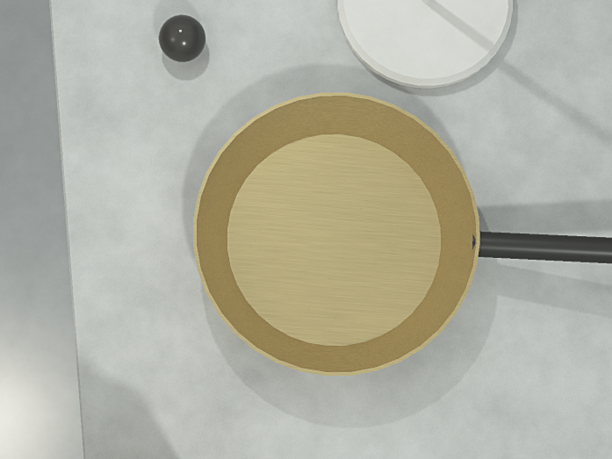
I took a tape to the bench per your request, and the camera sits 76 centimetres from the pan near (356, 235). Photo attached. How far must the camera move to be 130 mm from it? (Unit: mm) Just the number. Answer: 630
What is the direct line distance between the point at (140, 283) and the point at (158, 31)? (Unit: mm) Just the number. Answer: 167
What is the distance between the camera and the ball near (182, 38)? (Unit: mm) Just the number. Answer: 750
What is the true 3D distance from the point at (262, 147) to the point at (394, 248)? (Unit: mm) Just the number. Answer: 106
